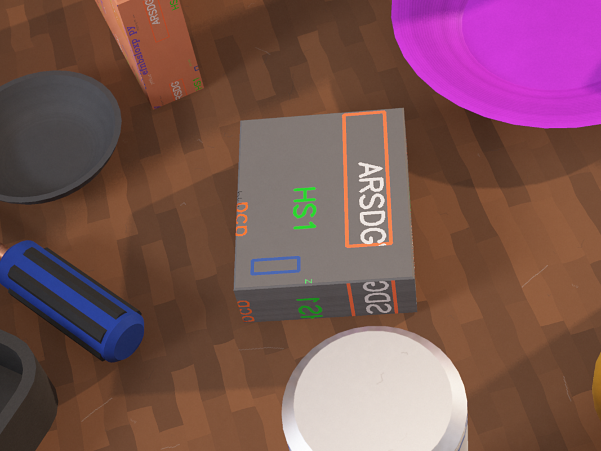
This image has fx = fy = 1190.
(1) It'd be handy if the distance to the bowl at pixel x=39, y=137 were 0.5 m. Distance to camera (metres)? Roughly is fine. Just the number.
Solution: 0.58
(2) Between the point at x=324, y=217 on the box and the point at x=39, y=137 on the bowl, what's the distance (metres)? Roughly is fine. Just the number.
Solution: 0.16
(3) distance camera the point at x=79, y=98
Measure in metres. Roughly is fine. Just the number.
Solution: 0.58
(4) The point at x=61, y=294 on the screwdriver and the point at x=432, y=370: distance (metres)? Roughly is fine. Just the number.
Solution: 0.22
